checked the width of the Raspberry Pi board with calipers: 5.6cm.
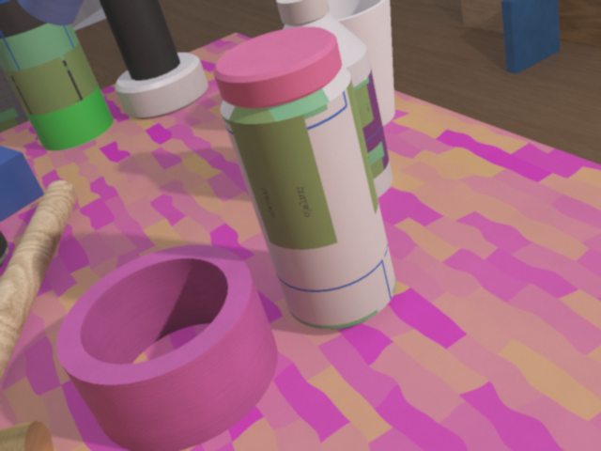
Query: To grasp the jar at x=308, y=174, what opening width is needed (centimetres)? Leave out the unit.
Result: 5.9
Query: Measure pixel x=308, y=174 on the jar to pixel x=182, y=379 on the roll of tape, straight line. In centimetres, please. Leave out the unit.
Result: 10.5
